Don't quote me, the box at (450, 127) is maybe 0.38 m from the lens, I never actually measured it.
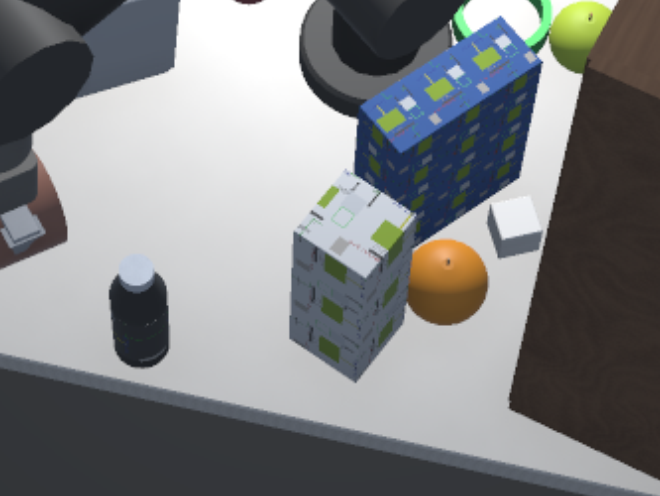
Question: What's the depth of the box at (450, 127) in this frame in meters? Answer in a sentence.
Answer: The depth is 2.22 m.

